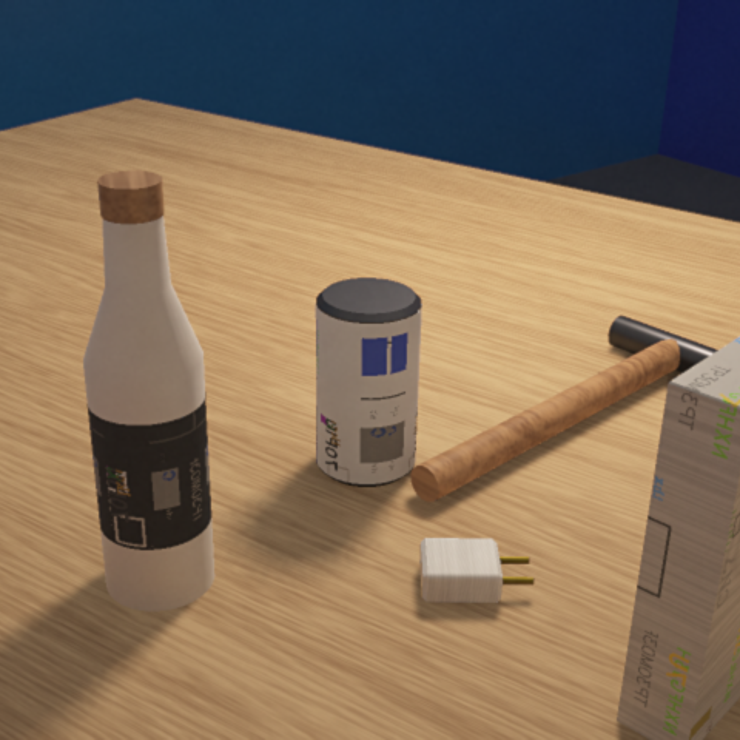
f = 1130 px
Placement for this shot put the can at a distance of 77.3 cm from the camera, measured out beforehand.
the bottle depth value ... 62.4 cm
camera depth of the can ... 77.3 cm
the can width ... 7.1 cm
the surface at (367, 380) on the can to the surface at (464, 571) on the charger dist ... 15.4 cm
